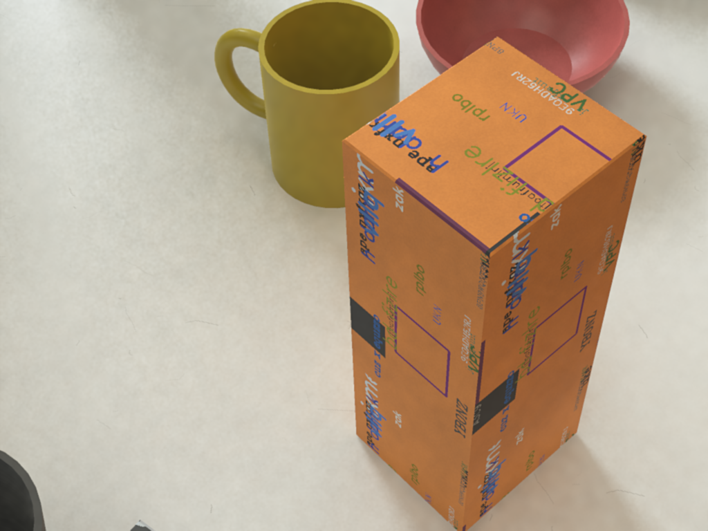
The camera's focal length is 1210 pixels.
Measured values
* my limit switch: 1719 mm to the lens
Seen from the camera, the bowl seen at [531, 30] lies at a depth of 740 mm.
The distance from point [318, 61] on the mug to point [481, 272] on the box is 305 mm.
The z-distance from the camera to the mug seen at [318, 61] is 668 mm.
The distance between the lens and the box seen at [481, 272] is 392 mm.
